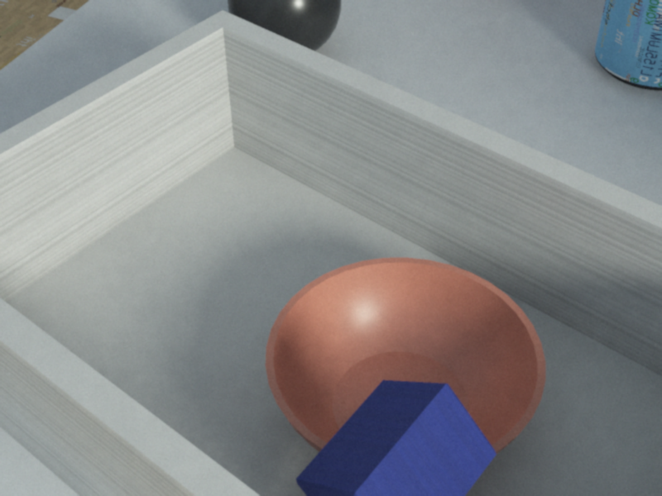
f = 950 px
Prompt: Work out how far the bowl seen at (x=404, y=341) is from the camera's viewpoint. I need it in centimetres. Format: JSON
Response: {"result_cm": 39}

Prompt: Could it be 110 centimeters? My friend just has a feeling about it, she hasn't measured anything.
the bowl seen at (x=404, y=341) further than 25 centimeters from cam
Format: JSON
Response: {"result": true}

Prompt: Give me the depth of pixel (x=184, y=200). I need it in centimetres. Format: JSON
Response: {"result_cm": 47}

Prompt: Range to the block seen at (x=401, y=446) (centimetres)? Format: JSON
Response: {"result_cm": 28}

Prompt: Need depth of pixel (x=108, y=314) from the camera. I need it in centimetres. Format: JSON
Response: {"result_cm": 42}

